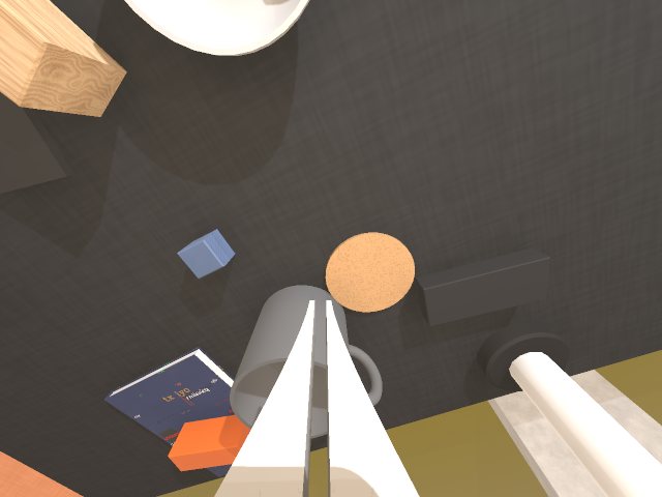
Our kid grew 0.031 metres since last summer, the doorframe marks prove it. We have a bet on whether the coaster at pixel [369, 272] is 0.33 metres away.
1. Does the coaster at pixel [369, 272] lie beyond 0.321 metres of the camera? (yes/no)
No
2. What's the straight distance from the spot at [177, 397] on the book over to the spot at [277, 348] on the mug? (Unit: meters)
0.217
